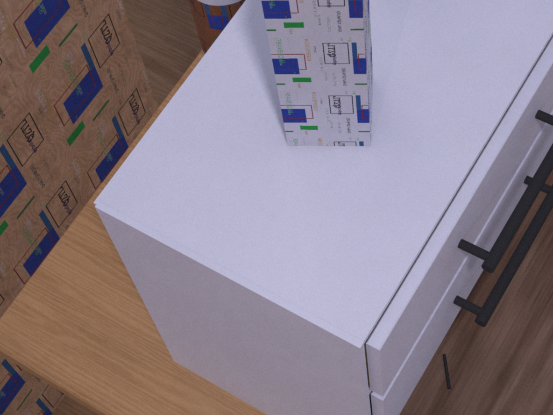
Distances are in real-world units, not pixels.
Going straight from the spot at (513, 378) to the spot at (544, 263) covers 13.5 centimetres.
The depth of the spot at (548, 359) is 117.9 centimetres.
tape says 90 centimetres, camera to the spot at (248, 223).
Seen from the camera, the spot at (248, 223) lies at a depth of 90 centimetres.
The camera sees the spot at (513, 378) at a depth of 117 centimetres.
